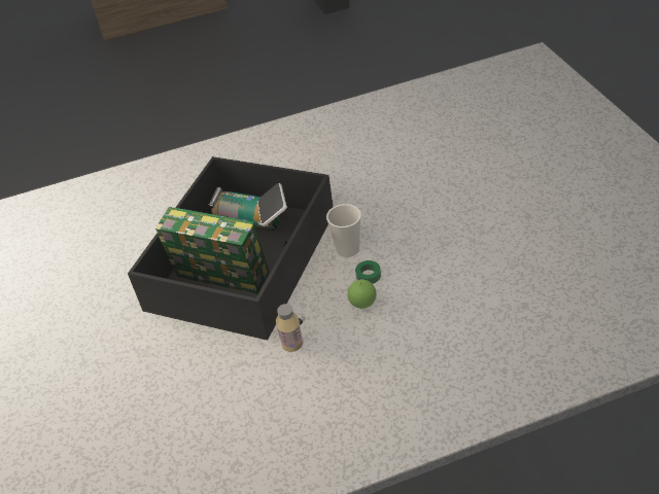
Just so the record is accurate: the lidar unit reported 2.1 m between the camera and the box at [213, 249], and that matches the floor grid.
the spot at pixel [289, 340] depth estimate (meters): 2.01
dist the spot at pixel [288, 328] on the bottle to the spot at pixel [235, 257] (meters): 0.25
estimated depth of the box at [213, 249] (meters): 2.1
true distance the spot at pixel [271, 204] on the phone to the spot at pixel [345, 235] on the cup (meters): 0.23
